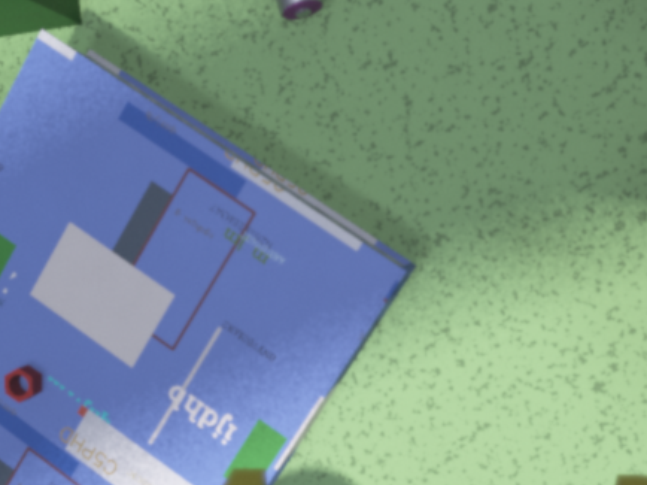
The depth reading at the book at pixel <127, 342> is 21.3 centimetres.
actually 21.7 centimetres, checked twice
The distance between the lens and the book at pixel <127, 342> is 21.7 centimetres.
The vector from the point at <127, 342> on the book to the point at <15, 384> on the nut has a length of 4.1 centimetres.
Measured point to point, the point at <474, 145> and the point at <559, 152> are 2.6 centimetres apart.
